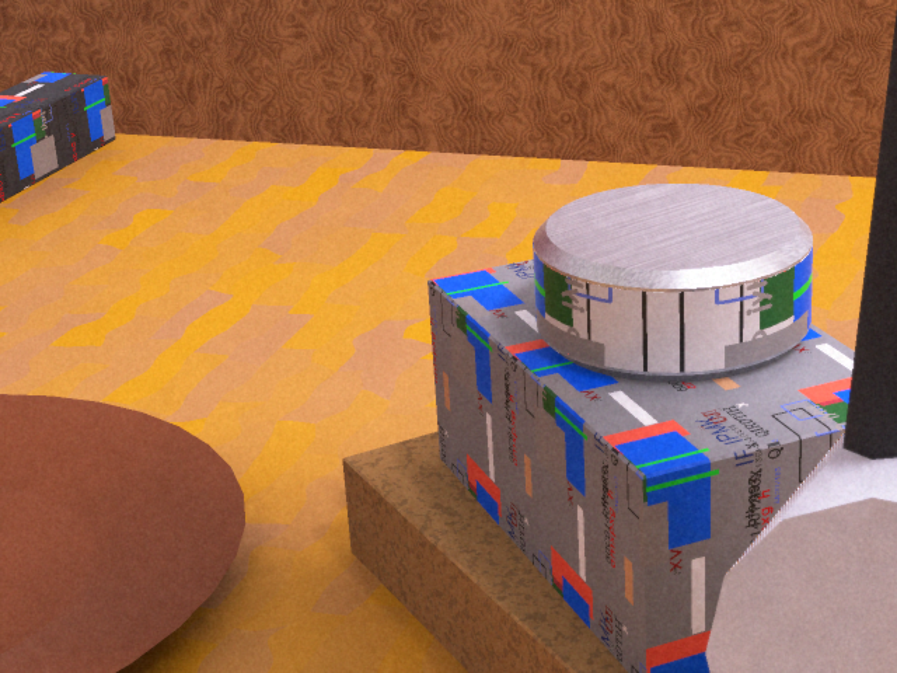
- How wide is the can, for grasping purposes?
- 0.082 metres
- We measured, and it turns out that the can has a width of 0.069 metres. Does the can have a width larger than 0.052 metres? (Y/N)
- Y
